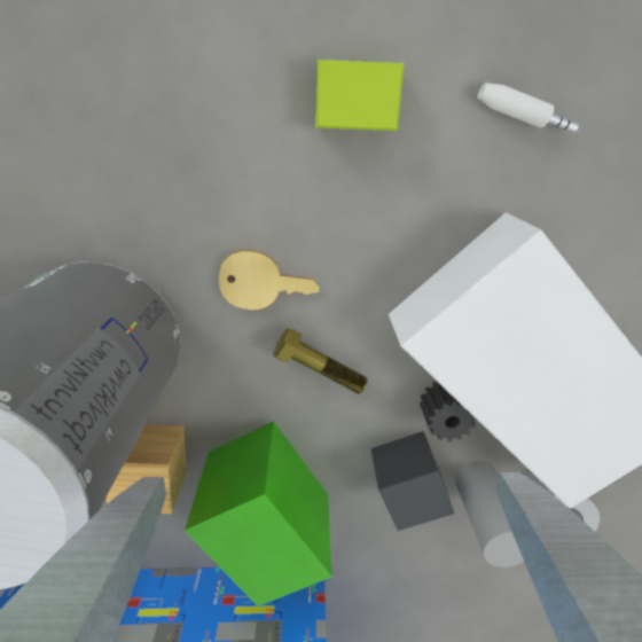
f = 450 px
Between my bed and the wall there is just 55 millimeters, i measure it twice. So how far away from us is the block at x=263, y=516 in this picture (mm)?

203 millimeters

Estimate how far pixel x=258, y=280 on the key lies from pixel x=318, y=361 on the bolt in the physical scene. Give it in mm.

48 millimeters

